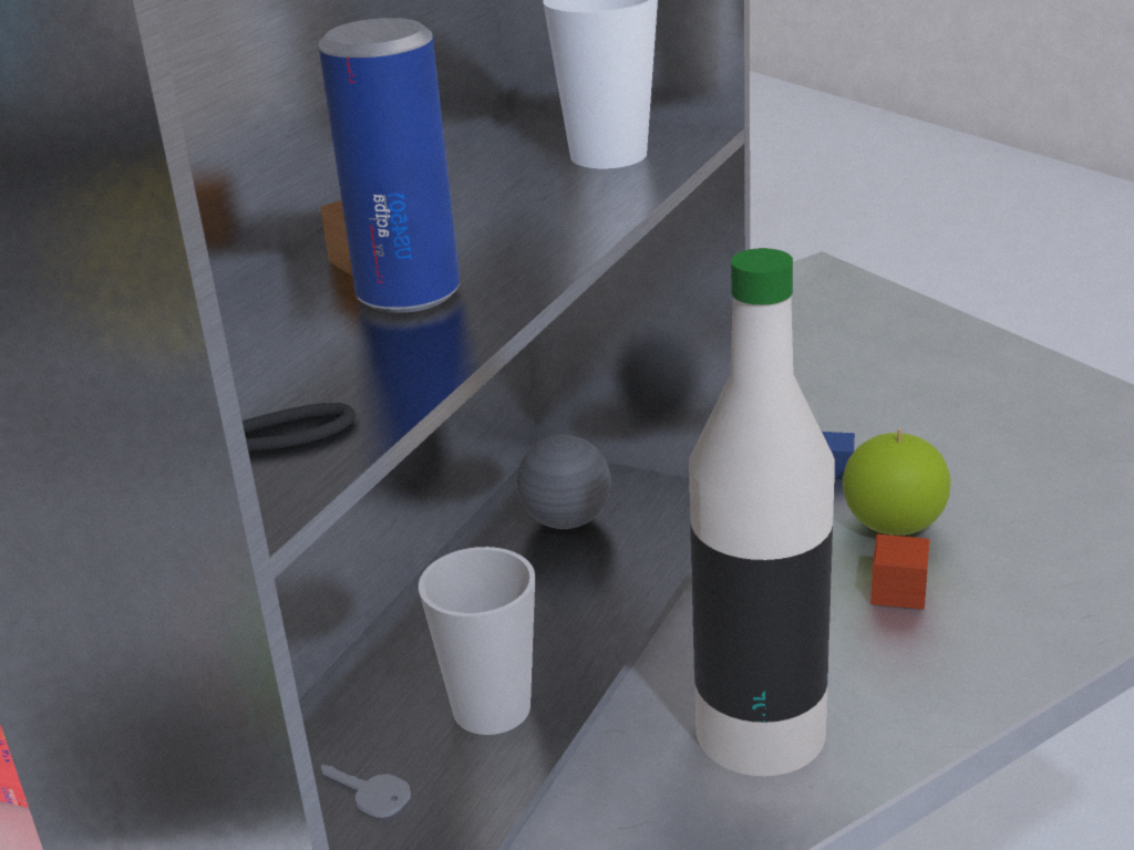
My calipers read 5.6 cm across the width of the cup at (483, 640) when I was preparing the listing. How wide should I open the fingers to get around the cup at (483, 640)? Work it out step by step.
Real size = 5.6 cm (your figure)
No estimate is needed, so the answer is 5.6 cm.
